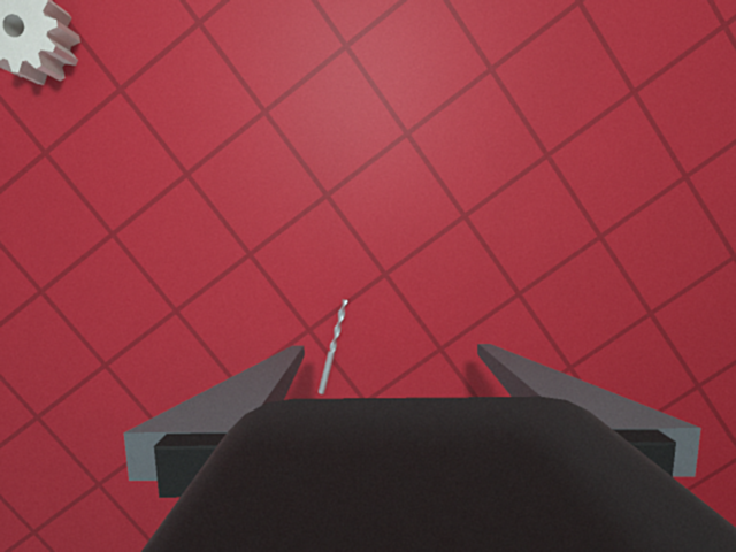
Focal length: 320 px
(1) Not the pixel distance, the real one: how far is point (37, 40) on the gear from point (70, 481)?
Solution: 9.8 inches.
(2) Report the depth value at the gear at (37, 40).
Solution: 6.2 inches.
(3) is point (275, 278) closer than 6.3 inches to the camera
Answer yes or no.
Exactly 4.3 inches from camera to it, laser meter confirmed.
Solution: Yes.
